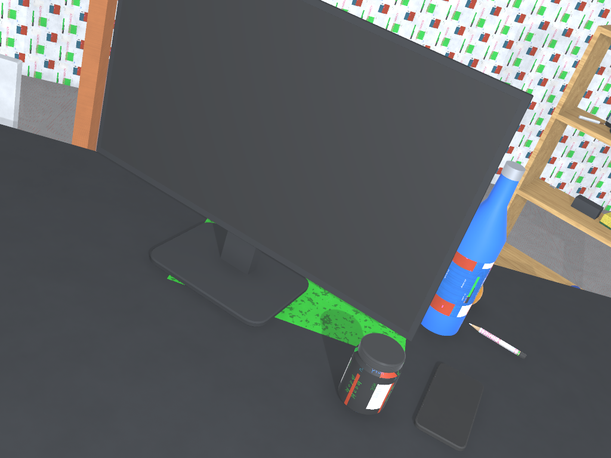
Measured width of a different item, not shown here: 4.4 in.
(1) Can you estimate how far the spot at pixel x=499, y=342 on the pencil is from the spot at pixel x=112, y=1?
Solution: Approximately 67.8 in.
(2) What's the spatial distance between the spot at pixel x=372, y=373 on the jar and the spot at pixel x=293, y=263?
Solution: Approximately 8.7 in.
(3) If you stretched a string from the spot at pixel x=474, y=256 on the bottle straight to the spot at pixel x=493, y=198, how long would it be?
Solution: Approximately 3.7 in.
